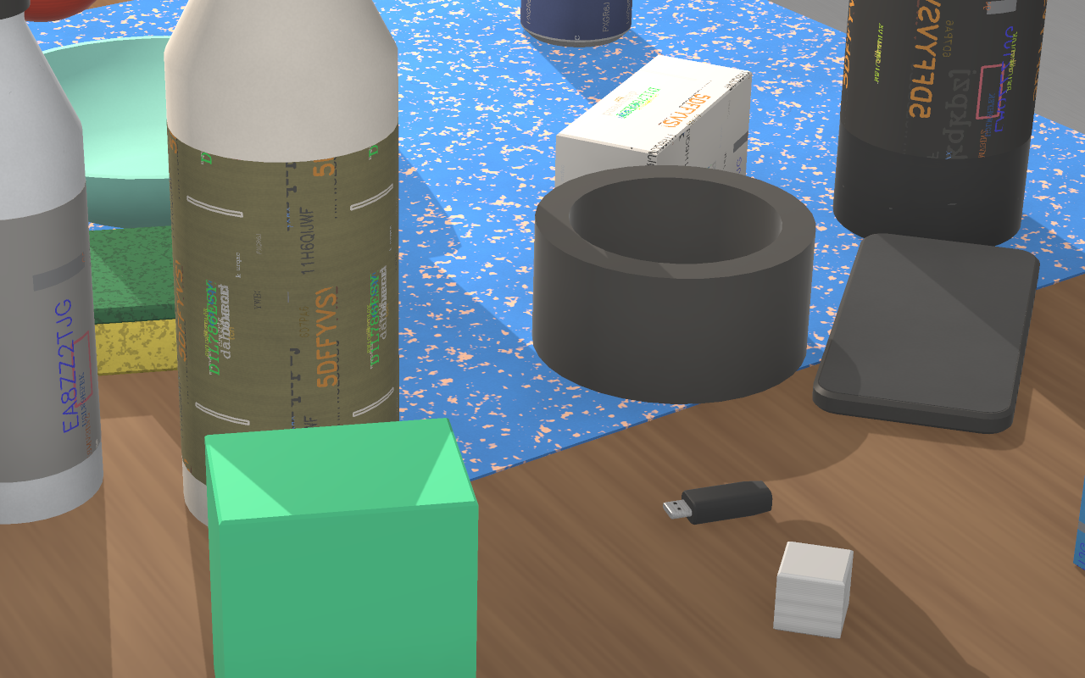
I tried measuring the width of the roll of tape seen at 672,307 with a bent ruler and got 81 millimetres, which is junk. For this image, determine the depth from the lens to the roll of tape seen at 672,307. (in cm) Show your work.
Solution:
True size ≈ 9.8 cm
Opposite edges: (533, 275), (811, 293)
Size in the image = √((811 - 533)² + (293 - 275)²) = 279 px
Focal length ≈ 2570 px
Distance = focal length × true size / size in the image = 2570 × 9.8 / 279 = 90.3 cm
